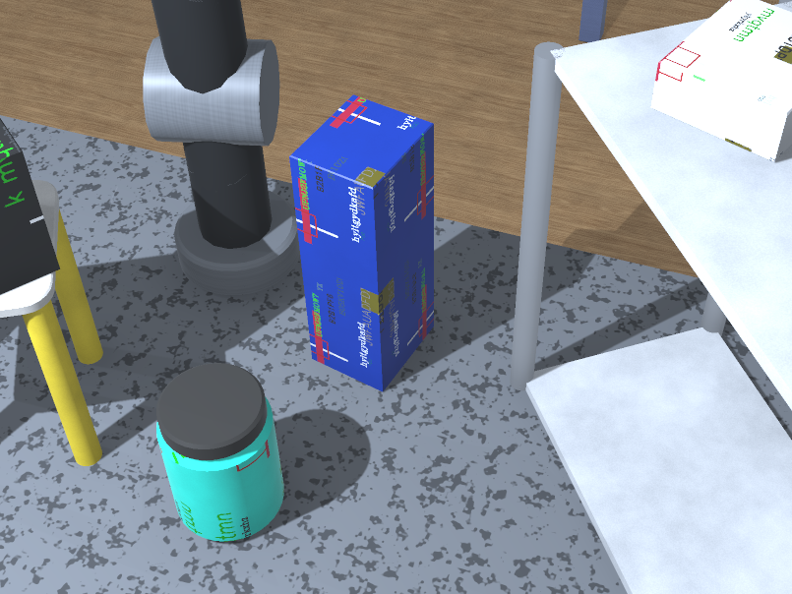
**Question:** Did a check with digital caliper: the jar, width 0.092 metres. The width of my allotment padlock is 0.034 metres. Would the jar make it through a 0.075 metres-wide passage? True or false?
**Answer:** False.

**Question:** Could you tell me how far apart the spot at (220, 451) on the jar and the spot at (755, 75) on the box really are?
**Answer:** 0.492 metres.

